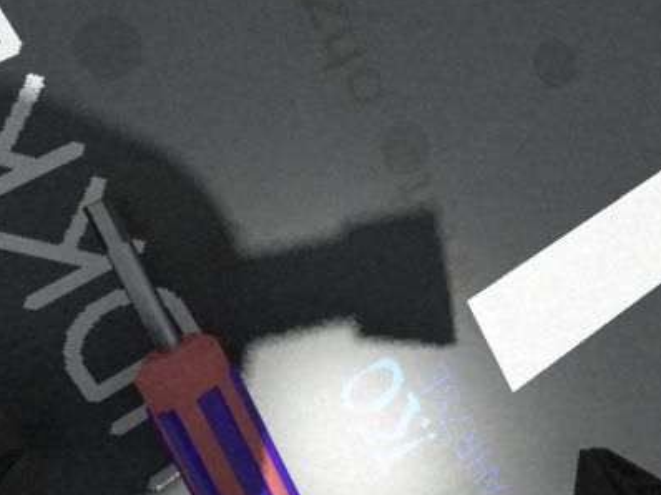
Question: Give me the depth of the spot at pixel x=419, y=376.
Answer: About 151 mm

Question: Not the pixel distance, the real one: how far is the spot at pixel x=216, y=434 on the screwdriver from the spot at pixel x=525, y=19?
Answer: About 132 mm

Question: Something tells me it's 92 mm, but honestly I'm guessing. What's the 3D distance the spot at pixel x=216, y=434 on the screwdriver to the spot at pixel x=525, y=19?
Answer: About 132 mm

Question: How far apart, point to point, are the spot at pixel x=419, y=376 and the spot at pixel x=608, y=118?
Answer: About 94 mm

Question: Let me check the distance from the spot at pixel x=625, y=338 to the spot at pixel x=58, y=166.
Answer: About 162 mm

